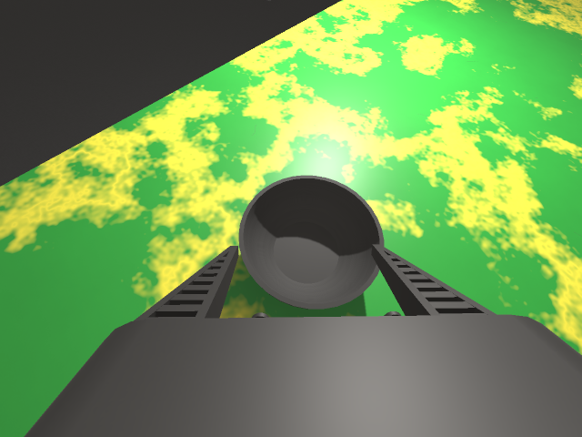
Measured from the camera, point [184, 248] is 0.19 metres away.
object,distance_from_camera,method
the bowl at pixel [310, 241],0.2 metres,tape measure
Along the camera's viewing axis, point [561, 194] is 0.25 metres out.
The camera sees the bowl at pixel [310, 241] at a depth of 0.2 metres.
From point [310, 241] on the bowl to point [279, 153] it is 0.1 metres.
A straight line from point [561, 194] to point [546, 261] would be 0.09 metres long.
